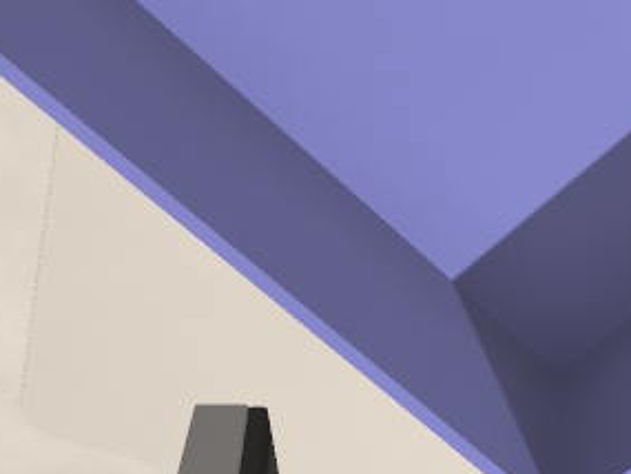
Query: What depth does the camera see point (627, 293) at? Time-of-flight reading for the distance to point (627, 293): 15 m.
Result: 15 m can't be right. It looks like about 15.4 inches.
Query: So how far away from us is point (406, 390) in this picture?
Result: 13 inches.
